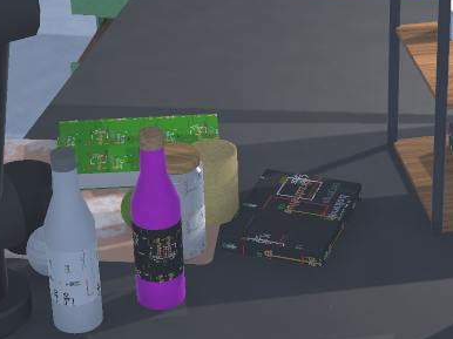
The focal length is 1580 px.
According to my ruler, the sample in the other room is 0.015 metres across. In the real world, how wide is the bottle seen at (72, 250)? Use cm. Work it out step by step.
Distance from the camera ≈ 184.9 cm
Endpoints: (46, 242), (95, 237)
Size in pixels = √((95 - 46)² + (242 - 237)²) = 49 px
Real size = distance from the camera × size in pixels / focal length = 184.9 × 49 / 1580 = 5.7 cm
